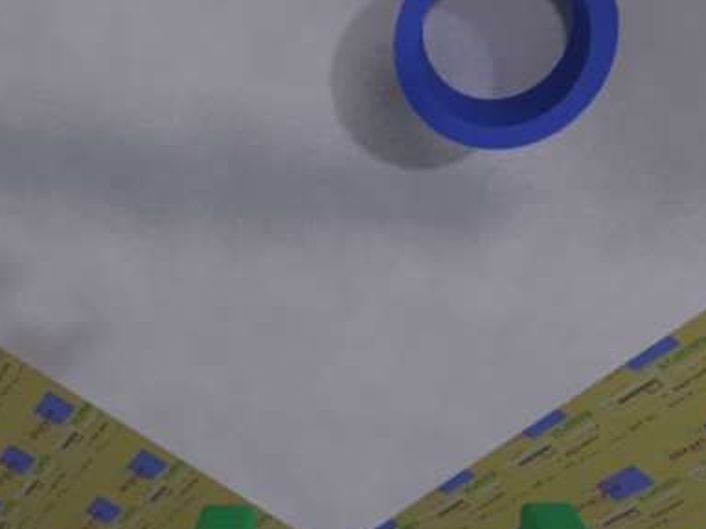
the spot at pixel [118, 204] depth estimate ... 405 millimetres
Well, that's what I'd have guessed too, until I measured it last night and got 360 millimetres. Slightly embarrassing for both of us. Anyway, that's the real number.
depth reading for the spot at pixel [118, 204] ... 360 millimetres
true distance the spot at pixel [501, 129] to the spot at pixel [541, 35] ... 56 millimetres
